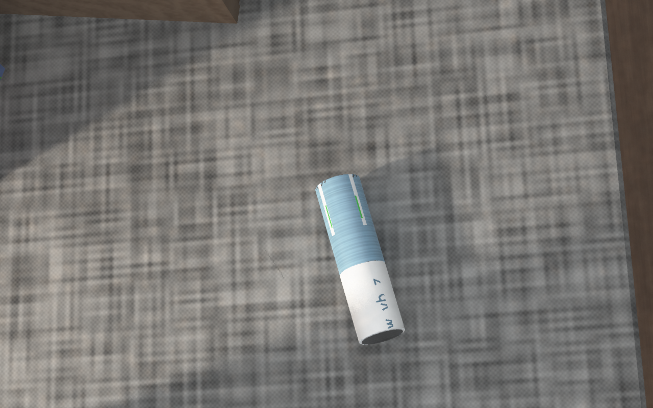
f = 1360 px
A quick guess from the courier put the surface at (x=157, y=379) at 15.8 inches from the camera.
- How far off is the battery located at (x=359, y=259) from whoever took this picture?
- 20.5 inches, roughly.
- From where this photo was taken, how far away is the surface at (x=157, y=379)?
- About 21.4 inches from the camera.
